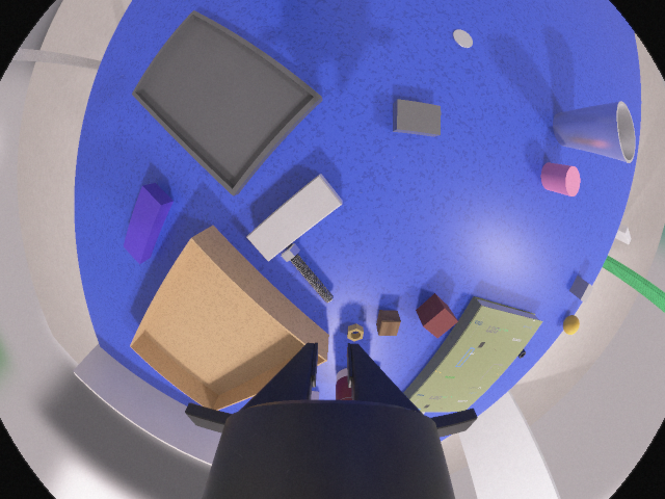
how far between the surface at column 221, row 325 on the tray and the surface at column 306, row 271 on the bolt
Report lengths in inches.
roughly 6.3 in

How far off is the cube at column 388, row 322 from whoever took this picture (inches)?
roughly 9.9 in

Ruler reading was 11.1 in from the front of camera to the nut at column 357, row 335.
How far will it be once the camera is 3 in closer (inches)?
8.1 in

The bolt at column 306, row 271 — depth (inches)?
roughly 9.5 in

